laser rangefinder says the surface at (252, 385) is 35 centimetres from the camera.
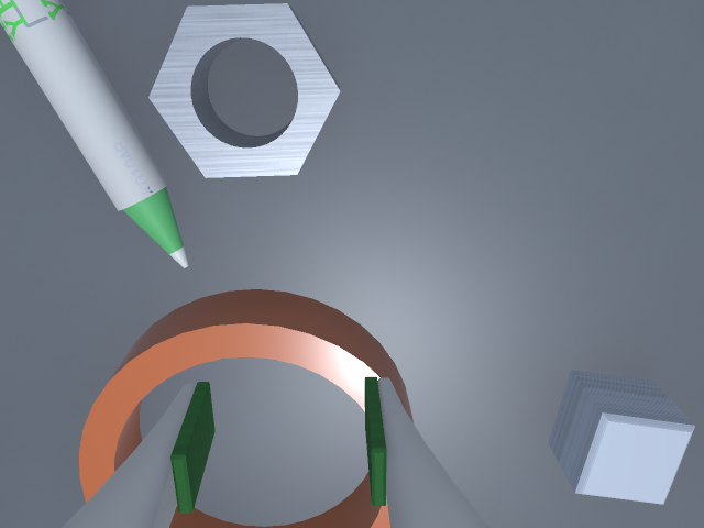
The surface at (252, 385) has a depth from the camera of 35 centimetres.
